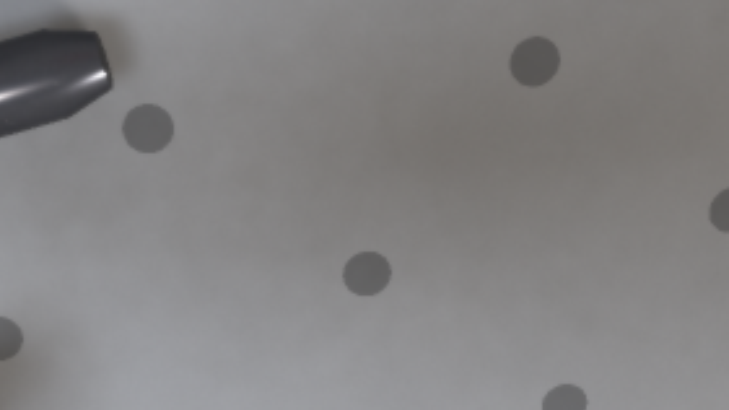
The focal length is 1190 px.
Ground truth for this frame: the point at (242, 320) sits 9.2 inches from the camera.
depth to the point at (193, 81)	8.5 inches.
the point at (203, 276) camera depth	9 inches.
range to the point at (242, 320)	9.2 inches.
